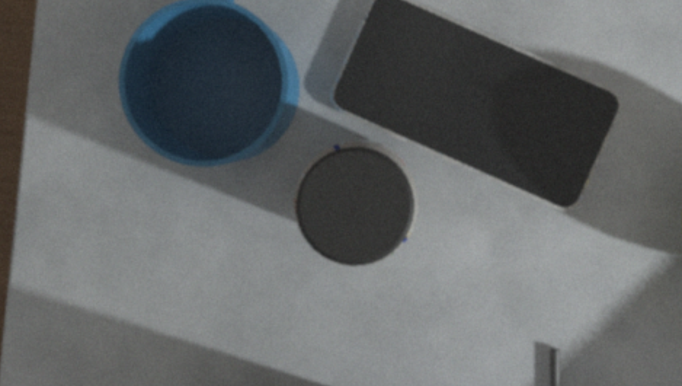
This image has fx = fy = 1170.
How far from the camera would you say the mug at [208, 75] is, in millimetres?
Approx. 670 mm.
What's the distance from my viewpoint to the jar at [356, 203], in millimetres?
Approx. 544 mm.
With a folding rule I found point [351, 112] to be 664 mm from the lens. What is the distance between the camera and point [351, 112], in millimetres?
664 mm.
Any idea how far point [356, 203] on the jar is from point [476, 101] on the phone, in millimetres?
Approx. 147 mm.
